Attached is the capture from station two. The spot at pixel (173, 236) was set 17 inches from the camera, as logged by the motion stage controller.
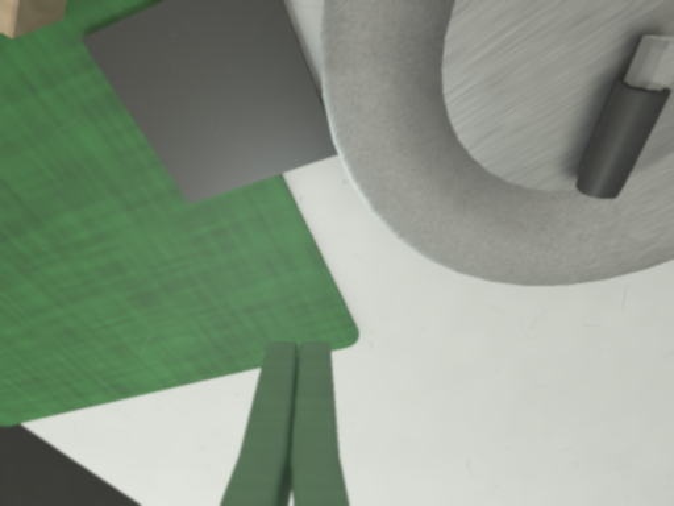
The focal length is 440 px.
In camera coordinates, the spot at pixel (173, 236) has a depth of 17 inches.
